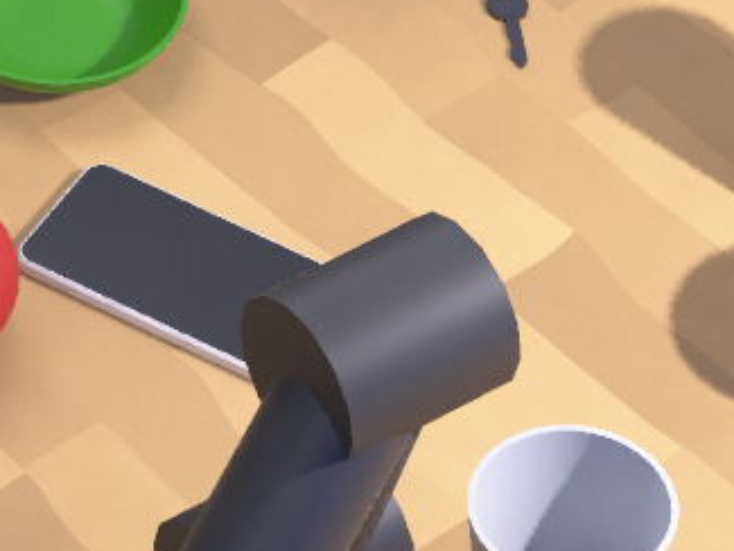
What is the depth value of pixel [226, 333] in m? 2.77 metres
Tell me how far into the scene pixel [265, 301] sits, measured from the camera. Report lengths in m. 2.36 metres
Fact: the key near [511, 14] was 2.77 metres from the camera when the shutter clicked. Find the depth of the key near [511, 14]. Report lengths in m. 2.77 metres
